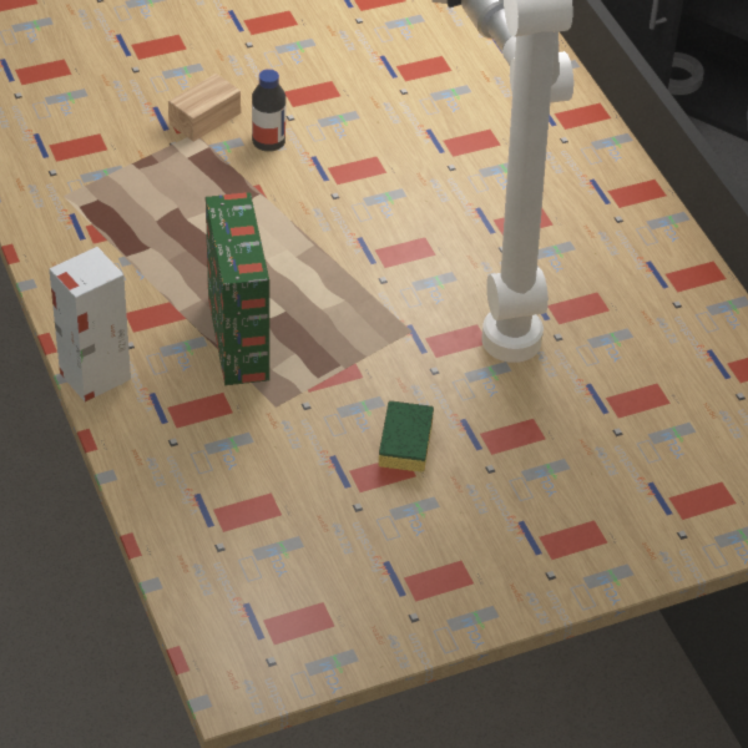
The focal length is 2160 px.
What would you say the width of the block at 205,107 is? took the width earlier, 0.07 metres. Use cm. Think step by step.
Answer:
True size = 7.0 cm (given)
Answer: 7.0 cm
